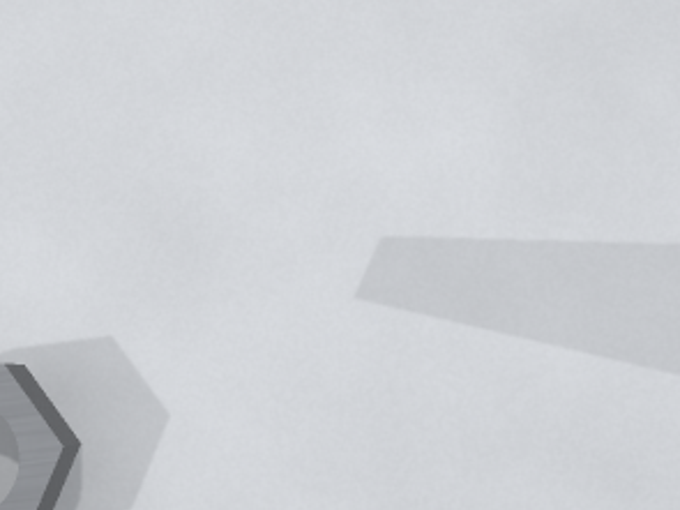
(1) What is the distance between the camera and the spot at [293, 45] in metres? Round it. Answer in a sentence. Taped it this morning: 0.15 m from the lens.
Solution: It's 0.15 m away.
